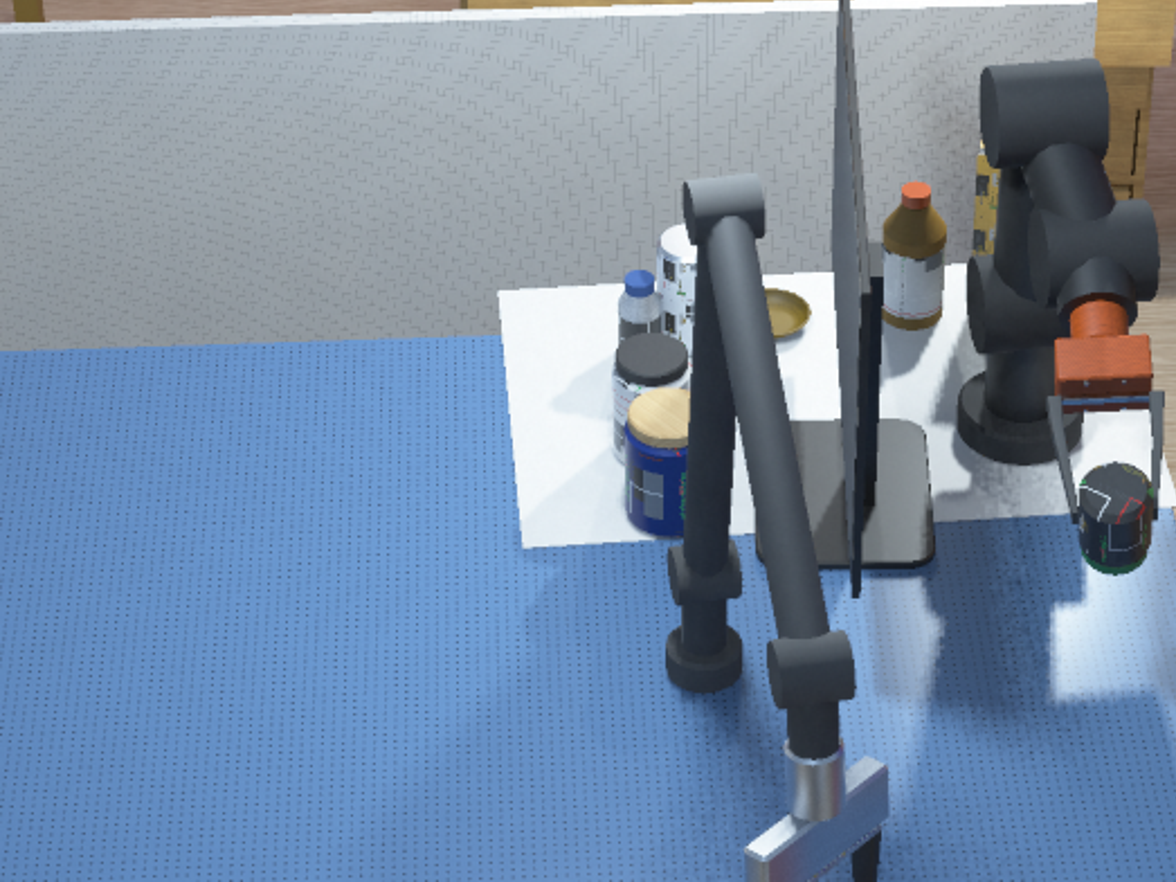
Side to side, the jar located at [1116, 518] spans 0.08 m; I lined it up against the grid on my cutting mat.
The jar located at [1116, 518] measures 0.08 m across.
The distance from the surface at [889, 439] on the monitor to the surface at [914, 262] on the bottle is 0.26 m.
